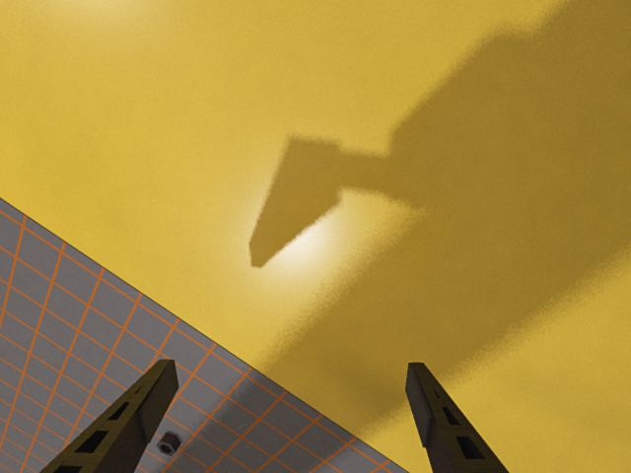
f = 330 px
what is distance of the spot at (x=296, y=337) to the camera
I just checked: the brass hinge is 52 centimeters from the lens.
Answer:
Approx. 17.5 centimeters.
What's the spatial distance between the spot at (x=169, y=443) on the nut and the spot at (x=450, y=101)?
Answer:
Approx. 26.2 centimeters.
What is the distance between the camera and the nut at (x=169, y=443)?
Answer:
Approx. 22.3 centimeters.
